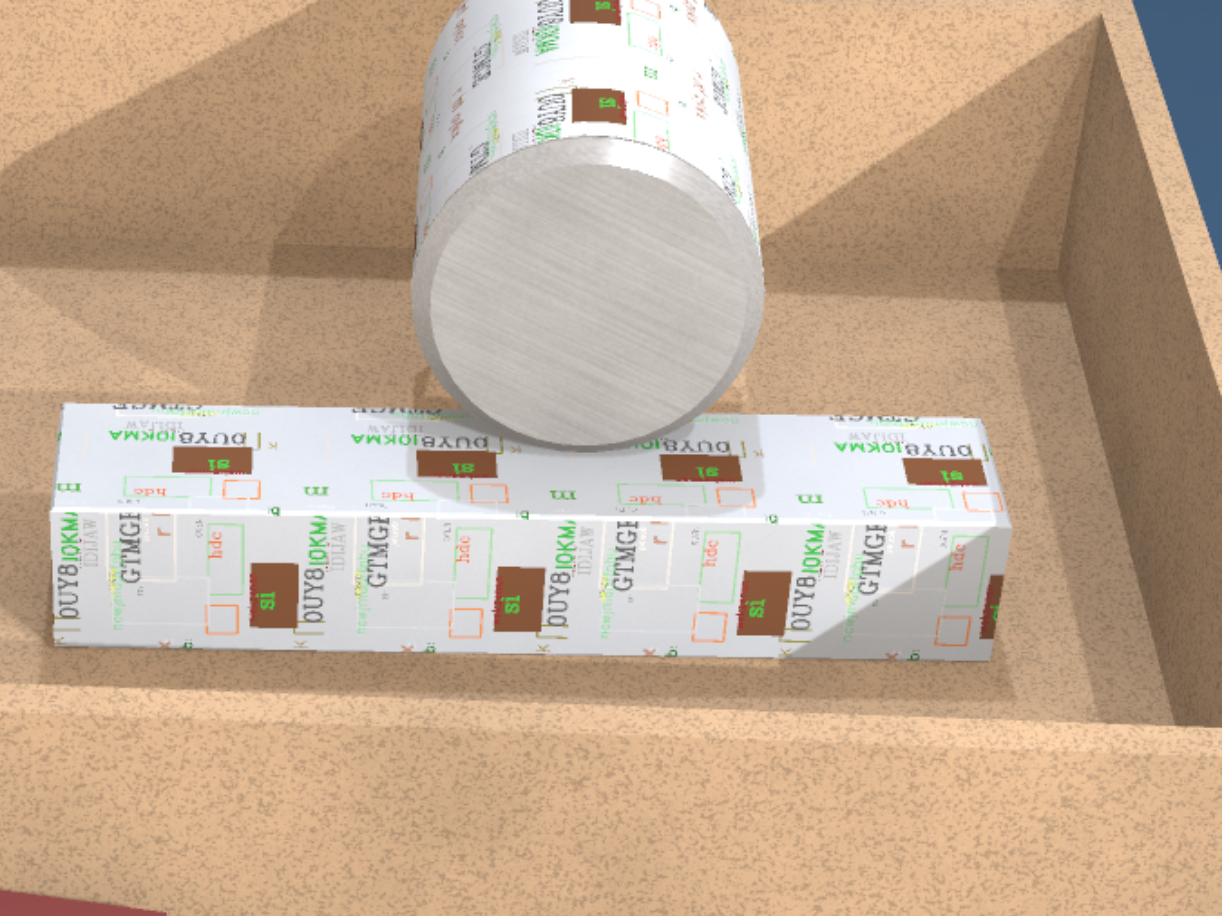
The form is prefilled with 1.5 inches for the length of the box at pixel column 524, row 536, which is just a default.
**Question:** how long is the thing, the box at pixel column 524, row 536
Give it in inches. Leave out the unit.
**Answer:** 8

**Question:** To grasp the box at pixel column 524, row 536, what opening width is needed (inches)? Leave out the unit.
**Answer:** 1.8

